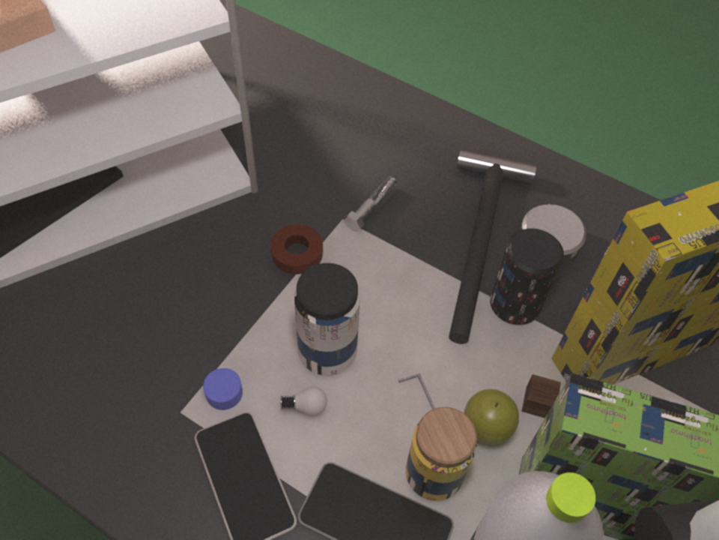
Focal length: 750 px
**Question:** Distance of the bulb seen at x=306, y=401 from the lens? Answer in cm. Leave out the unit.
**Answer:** 84.9

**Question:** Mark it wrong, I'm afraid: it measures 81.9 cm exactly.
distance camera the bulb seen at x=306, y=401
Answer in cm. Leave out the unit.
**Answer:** 81.9

